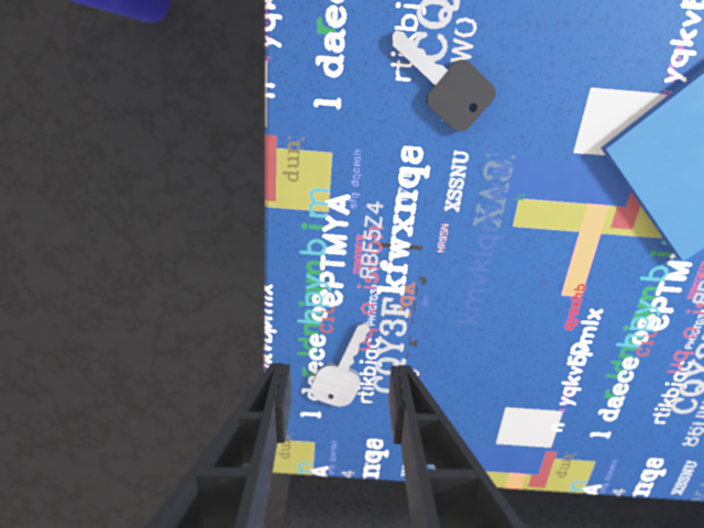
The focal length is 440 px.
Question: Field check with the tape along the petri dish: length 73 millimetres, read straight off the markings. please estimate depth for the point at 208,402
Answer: 1273 millimetres

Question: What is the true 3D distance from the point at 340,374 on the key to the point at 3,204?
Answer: 1164 millimetres

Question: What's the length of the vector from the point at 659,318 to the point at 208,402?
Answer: 1239 millimetres

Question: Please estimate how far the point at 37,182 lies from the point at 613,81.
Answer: 1197 millimetres

